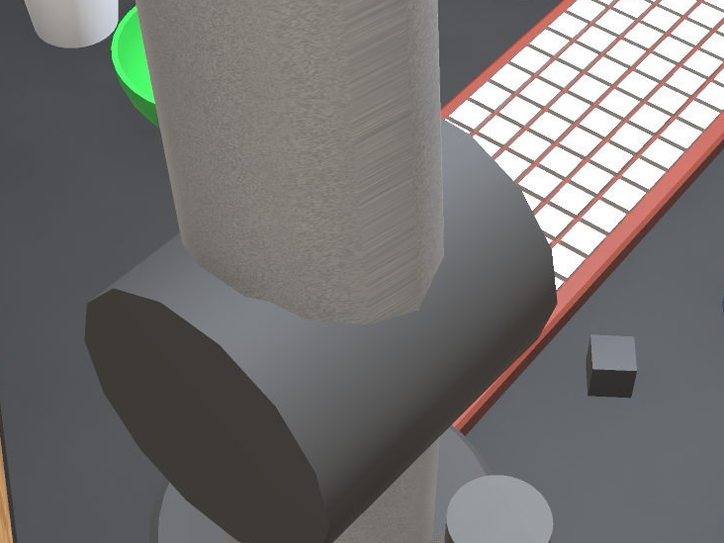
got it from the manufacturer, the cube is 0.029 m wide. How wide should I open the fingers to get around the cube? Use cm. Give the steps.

True size ≈ 2.9 cm (your figure)
So the width is 2.9 cm.
